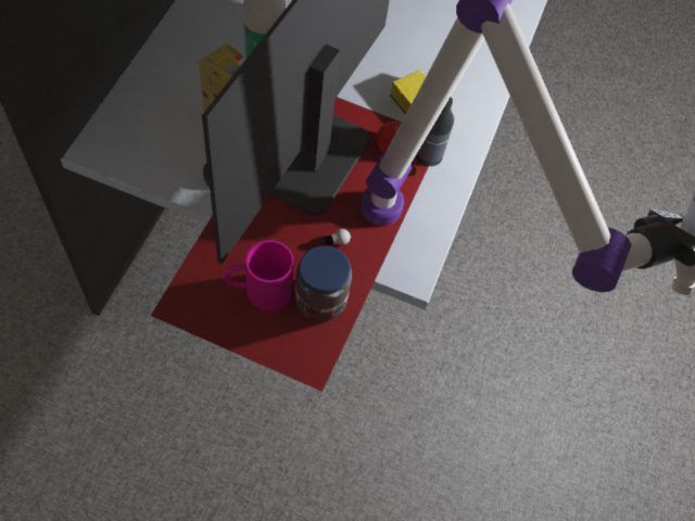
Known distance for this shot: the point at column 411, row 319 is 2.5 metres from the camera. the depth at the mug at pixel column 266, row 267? 1.612 metres
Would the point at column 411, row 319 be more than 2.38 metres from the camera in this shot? yes
